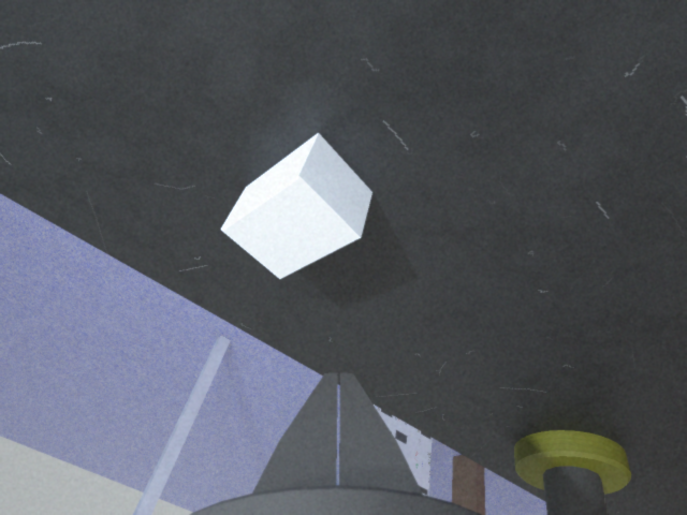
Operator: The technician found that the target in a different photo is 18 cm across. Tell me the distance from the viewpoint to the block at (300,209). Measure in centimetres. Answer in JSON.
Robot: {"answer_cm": 20}
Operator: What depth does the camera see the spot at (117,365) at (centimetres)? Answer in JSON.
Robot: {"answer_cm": 203}
